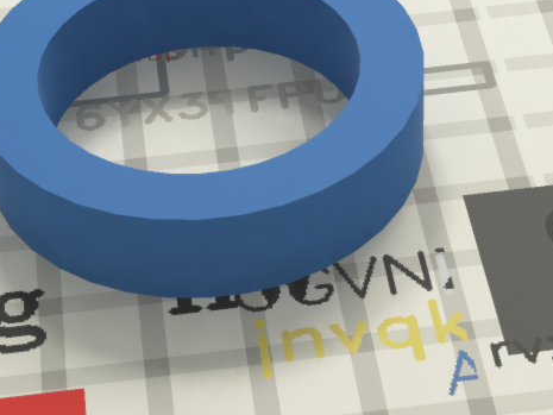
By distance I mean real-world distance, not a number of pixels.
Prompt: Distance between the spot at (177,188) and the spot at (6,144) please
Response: 43 mm.

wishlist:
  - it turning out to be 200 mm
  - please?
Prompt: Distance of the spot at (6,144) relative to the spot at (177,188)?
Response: 43 mm.

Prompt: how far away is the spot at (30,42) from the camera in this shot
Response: 463 mm.

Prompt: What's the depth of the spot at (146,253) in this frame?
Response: 423 mm.

